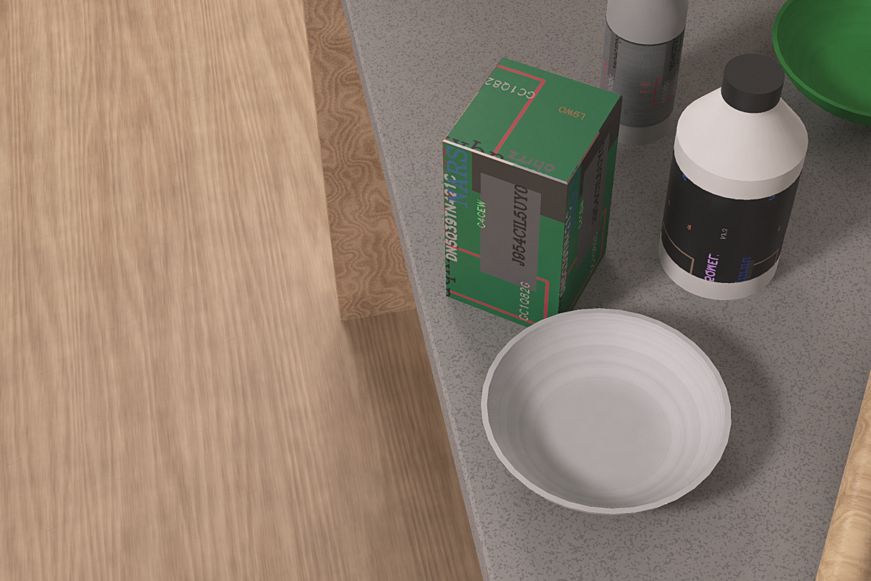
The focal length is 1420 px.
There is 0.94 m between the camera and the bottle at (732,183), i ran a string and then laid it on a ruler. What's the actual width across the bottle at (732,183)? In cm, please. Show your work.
Depth = 94.0 cm (as stated)
Opposite edges: (672, 161), (796, 192)
Apparent size = √((796 − 672)² + (192 − 161)²) = 128 px
Physical size = depth × apparent size ÷ focal length = 94.0 × 128 ÷ 1420 = 8.5 cm
